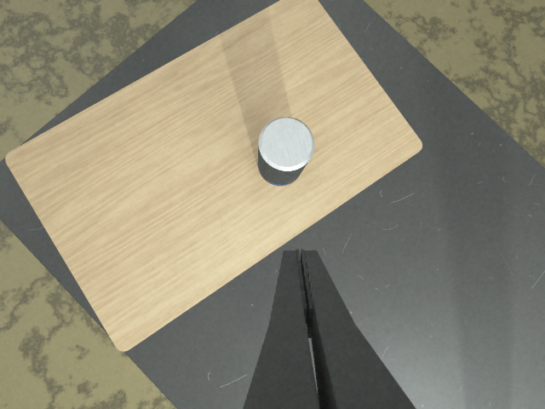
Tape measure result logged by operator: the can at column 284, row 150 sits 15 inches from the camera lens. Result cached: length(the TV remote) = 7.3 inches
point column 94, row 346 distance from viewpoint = 41.8 inches.
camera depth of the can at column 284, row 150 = 15 inches.
